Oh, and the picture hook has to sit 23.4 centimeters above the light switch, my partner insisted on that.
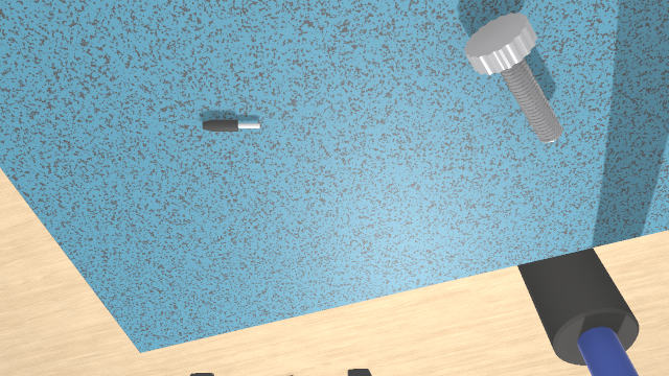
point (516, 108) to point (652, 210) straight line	18.3 centimeters
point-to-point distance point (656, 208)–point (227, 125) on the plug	39.9 centimeters
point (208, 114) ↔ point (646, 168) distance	38.2 centimeters
